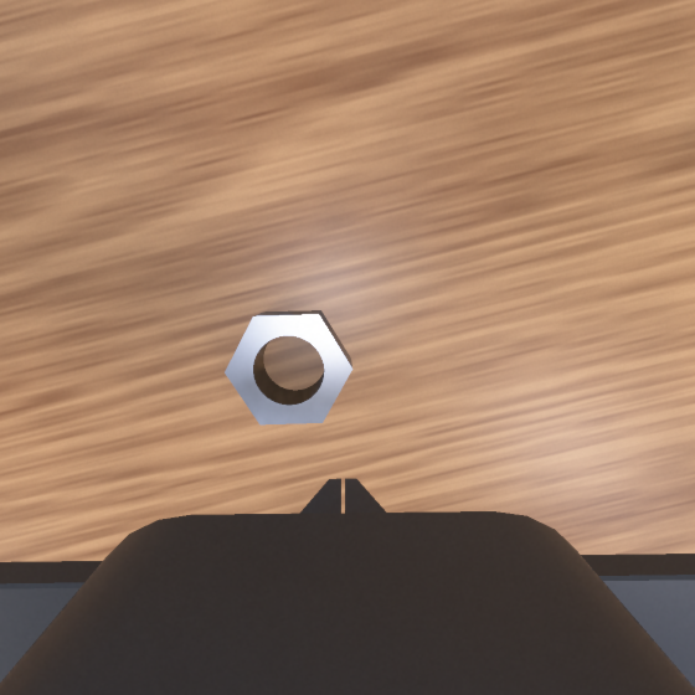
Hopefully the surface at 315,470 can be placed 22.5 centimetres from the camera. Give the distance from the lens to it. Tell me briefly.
Approximately 17.4 centimetres.
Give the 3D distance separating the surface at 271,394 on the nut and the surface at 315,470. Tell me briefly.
Estimated: 4.2 centimetres.
